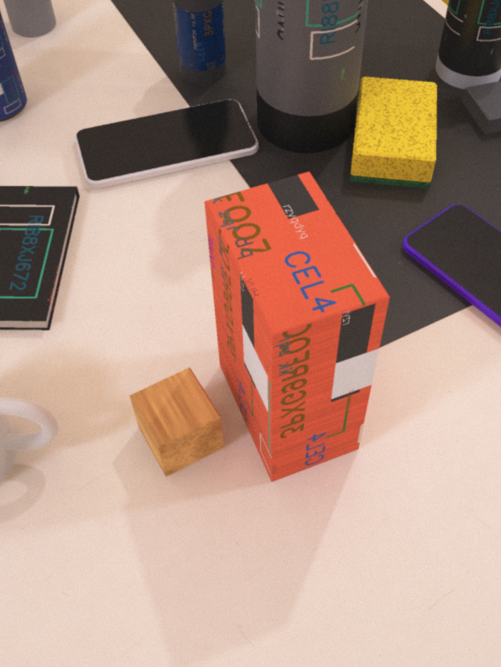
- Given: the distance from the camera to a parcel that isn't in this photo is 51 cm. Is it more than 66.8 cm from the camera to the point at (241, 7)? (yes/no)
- Yes.
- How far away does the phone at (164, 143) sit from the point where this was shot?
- 66.3 cm.
